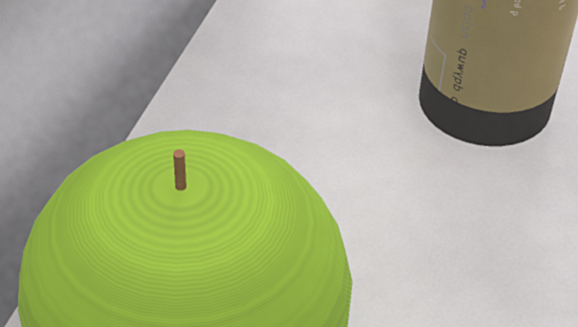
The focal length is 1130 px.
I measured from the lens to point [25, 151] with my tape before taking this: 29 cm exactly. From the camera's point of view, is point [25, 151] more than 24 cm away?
yes
